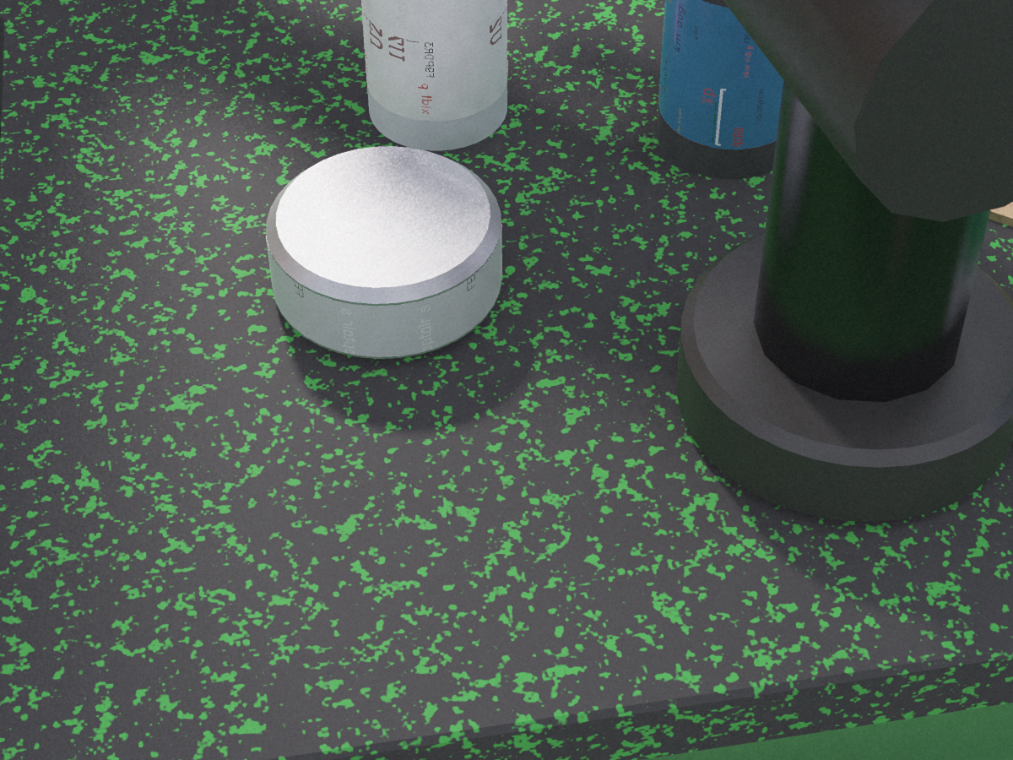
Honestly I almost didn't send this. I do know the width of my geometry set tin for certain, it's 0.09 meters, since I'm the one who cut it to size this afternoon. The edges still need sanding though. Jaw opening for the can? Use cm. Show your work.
Distance ≈ 68.3 cm
Edges: (268, 252), (501, 252)
Span in pixels = 501 - 268 = 233 px
Focal length ≈ 1920 px
Physical span = distance · span in pixels / focal length = 68.3 · 233 / 1920 = 8.3 cm
